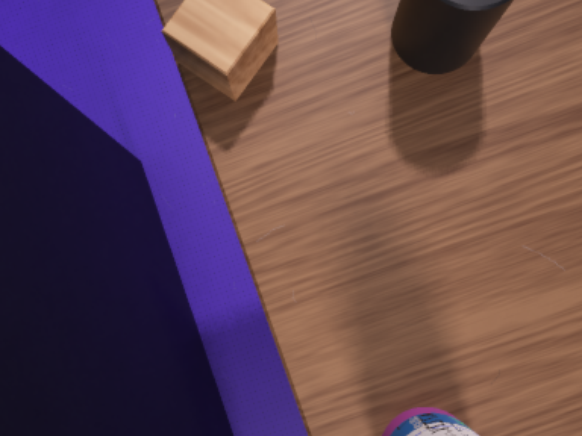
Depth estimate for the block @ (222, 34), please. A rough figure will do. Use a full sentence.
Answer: The block @ (222, 34) sits 28 cm from the camera.
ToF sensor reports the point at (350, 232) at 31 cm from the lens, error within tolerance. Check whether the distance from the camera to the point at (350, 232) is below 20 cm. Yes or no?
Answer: no
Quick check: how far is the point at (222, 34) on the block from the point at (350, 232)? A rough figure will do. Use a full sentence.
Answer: The direct distance between the point at (222, 34) on the block and the point at (350, 232) works out to 12 cm.
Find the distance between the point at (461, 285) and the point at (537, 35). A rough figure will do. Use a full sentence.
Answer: The direct distance between the point at (461, 285) and the point at (537, 35) works out to 14 cm.
